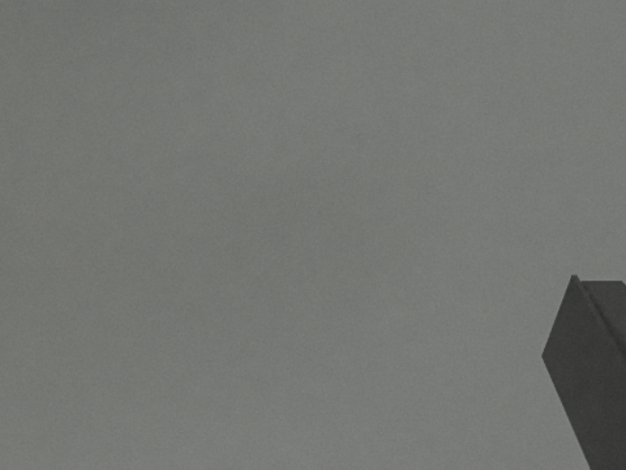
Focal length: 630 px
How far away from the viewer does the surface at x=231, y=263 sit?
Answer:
17.2 cm
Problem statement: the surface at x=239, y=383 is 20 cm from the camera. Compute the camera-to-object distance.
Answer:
20 cm
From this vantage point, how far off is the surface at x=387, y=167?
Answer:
15.3 cm
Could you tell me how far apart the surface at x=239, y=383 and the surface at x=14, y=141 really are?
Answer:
10 cm
